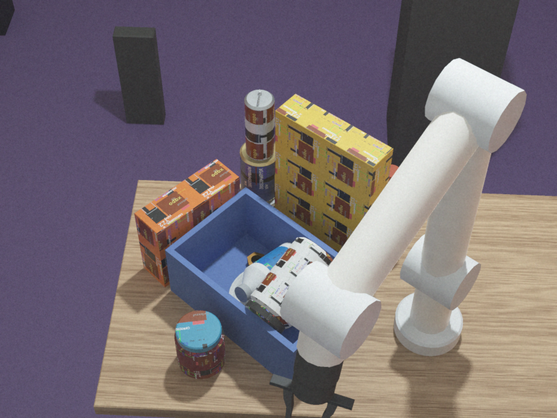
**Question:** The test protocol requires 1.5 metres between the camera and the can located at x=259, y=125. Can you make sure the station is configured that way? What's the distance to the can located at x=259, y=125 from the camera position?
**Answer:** about 1.61 metres

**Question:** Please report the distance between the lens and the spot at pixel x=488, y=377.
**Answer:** about 1.56 metres

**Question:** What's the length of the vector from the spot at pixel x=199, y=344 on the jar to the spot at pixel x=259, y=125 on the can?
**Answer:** about 0.4 metres

